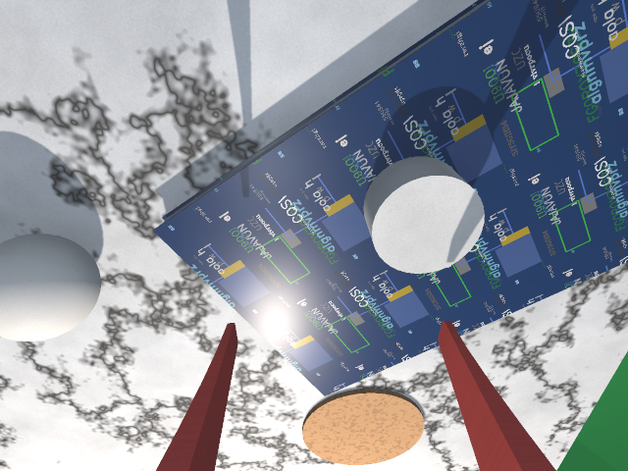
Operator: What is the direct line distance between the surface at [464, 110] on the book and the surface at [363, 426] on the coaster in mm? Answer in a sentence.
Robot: Going straight from the surface at [464, 110] on the book to the surface at [363, 426] on the coaster covers 244 millimetres.
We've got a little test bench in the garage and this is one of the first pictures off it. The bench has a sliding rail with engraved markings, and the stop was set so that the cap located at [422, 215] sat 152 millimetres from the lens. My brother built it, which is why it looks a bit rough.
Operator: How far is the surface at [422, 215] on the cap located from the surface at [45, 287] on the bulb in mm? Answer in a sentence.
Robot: The surface at [422, 215] on the cap and the surface at [45, 287] on the bulb are 167 millimetres apart.
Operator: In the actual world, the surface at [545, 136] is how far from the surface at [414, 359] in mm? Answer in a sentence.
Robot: The vector from the surface at [545, 136] to the surface at [414, 359] has a length of 164 millimetres.
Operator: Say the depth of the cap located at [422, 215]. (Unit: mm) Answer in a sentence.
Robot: The distance between the lens and the cap located at [422, 215] is 152 millimetres.
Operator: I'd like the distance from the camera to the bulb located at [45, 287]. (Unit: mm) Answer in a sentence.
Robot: The bulb located at [45, 287] has a depth from the camera of 160 millimetres.
